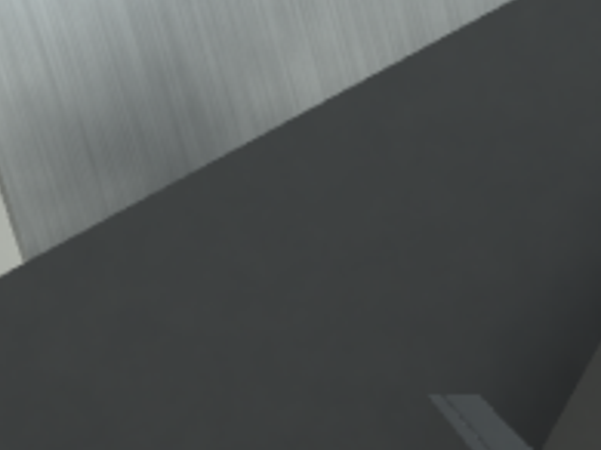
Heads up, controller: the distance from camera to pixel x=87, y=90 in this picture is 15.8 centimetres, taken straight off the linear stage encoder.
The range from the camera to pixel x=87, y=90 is 15.8 centimetres.
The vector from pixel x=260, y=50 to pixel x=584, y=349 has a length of 8.3 centimetres.
